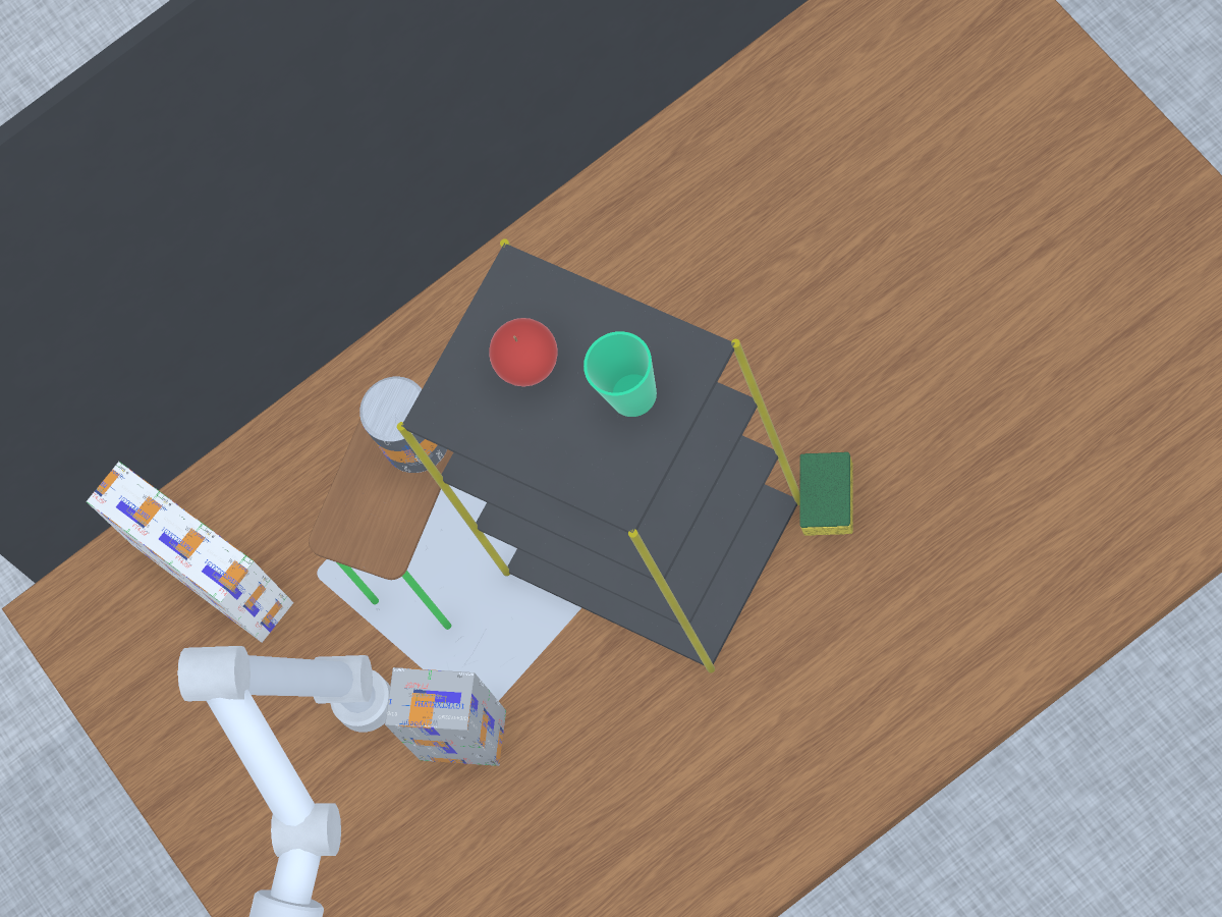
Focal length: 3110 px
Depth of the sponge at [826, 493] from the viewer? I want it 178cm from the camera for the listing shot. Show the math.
Actual span ≈ 6.0 cm
Edge pixels: (799, 494), (852, 494)
Span in the image = 852 - 799 = 53 px
Distance = focal length * actual span / span in the image = 3110 * 6.0 / 53 = 352.1 cm
